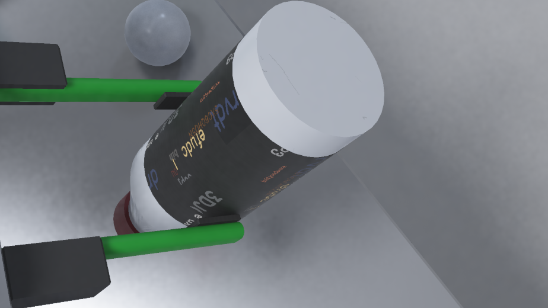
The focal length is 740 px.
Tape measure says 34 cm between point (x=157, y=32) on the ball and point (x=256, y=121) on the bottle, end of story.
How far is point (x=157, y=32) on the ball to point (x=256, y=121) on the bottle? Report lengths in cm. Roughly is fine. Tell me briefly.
According to the information above, 34 cm.

